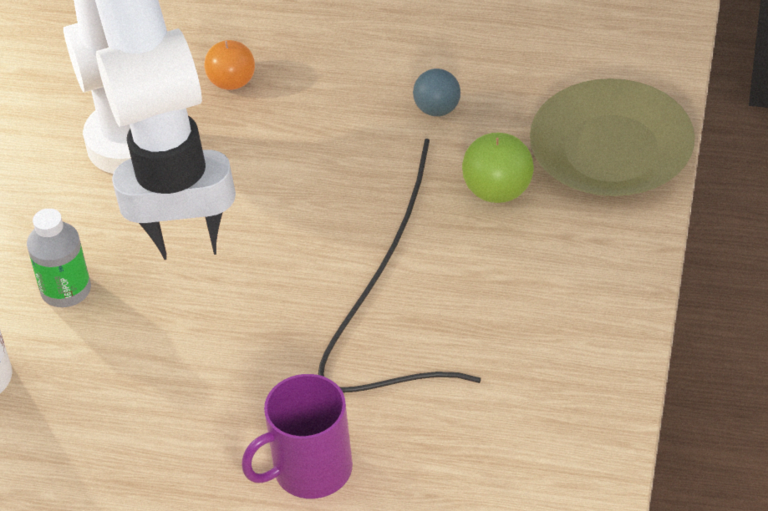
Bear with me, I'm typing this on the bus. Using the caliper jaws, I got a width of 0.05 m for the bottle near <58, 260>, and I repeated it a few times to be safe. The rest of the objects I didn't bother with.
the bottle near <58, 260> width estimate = 0.05 m
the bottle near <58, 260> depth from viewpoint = 2.02 m
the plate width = 0.17 m
